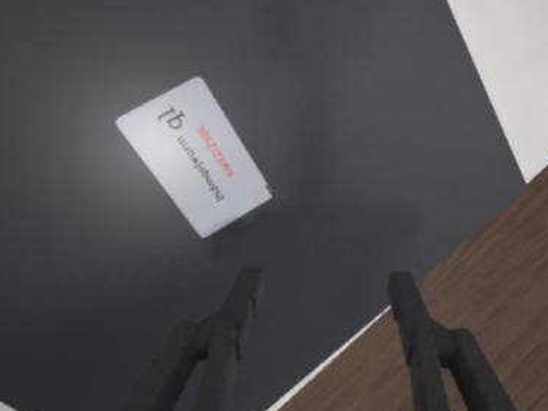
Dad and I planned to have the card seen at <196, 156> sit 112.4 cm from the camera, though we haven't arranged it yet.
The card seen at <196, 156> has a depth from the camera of 22.3 cm.
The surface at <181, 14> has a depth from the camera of 20 cm.
